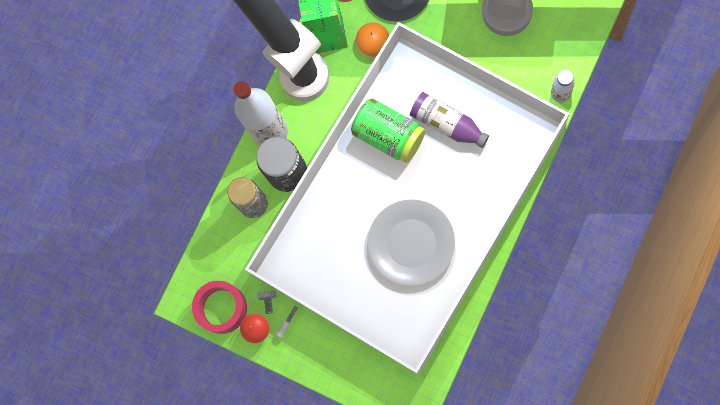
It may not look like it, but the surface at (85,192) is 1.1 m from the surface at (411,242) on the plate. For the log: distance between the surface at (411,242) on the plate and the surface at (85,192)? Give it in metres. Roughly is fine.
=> 1.1 m.
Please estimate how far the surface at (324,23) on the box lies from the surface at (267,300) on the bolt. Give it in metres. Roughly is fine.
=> 0.5 m.
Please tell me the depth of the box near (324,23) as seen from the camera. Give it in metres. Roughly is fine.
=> 1.8 m.
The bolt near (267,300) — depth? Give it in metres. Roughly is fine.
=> 1.8 m.
